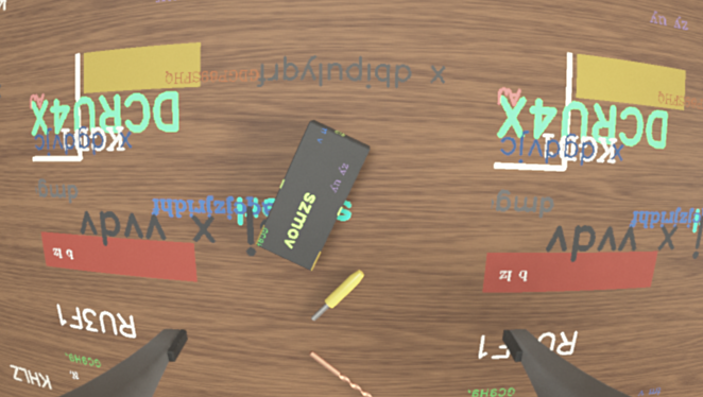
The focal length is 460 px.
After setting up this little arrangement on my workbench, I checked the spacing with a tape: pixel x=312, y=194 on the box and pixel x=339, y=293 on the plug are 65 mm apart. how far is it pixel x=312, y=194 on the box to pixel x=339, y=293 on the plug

You said it's 65 mm.

